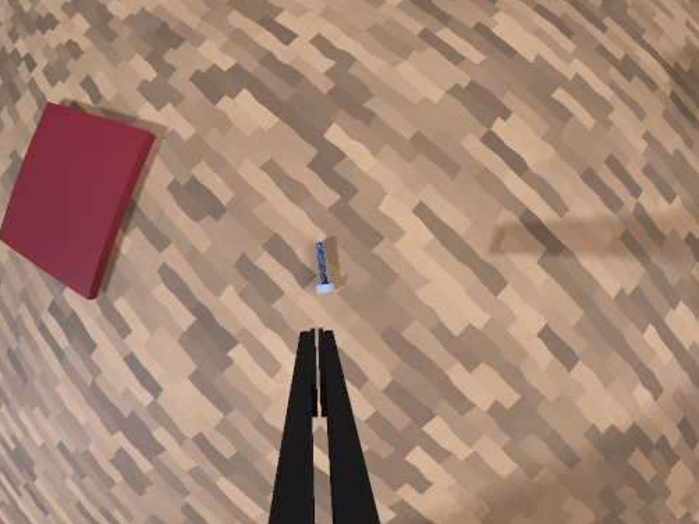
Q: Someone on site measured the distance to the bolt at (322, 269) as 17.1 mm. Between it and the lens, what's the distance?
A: About 17.1 cm, going by the photo. Is 17.1 mm a typo?
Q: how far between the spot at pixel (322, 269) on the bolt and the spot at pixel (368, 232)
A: approximately 2.6 cm
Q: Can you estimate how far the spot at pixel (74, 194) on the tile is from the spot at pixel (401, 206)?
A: approximately 17.4 cm
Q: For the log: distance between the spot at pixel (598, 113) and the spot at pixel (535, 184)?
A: approximately 5.8 cm
